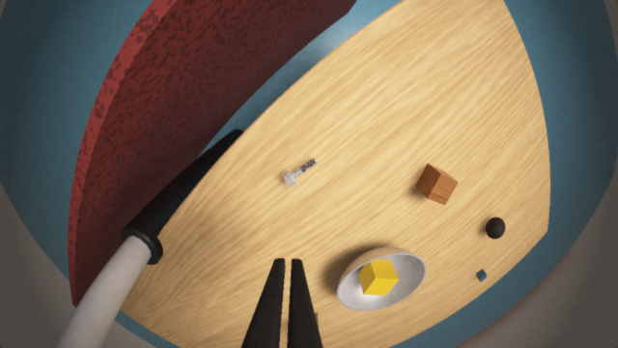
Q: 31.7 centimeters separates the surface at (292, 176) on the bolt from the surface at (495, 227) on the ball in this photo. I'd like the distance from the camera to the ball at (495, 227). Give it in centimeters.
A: 24.7 centimeters
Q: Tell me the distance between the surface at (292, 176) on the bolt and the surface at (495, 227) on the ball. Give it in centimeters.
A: 31.7 centimeters
